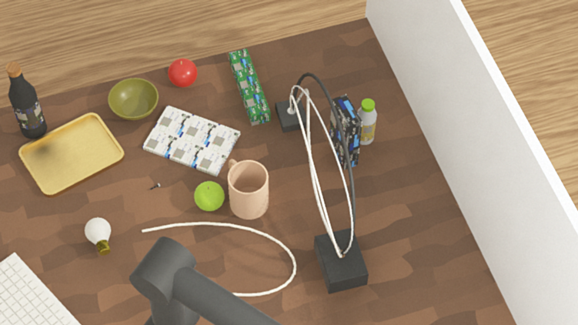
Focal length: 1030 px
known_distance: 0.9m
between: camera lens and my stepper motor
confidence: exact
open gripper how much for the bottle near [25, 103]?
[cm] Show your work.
Distance from the camera ~ 230.4 cm
Edges: (11, 104), (36, 95)
Span in the image = sqrt((36 - 11)**2 + (104 - 95)**2) = 27 px
Physical span = distance from the camera * span in the image / focal length = 230.4 * 27 / 1030 = 6.0 cm
